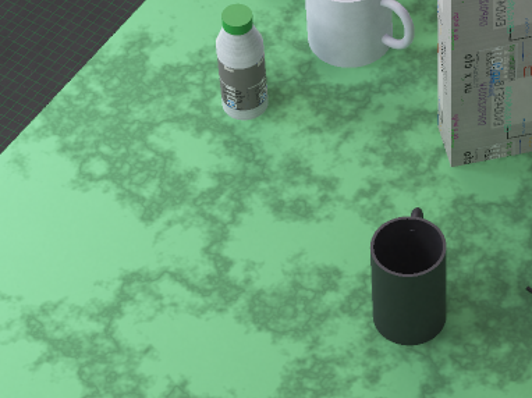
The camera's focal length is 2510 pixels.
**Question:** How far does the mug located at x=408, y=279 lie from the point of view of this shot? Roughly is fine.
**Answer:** 7 feet

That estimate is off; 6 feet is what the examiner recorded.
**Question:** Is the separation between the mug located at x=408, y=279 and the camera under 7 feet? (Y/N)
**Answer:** Y

